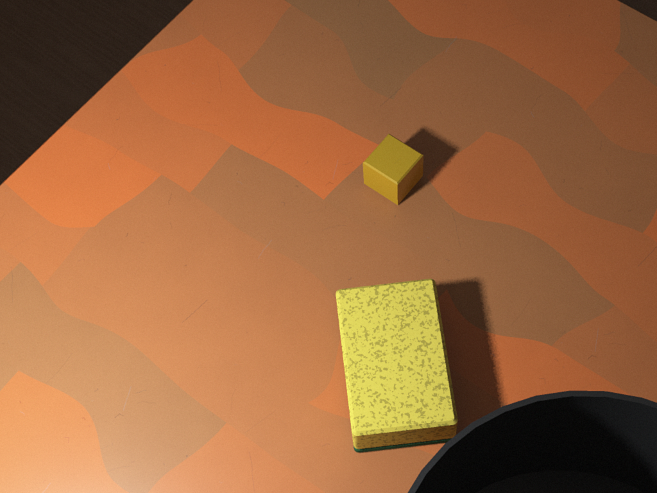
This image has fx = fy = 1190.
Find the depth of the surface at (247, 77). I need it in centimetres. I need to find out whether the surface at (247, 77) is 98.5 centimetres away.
82.7 centimetres.
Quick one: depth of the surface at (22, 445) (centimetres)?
The camera is 71 centimetres from the surface at (22, 445).
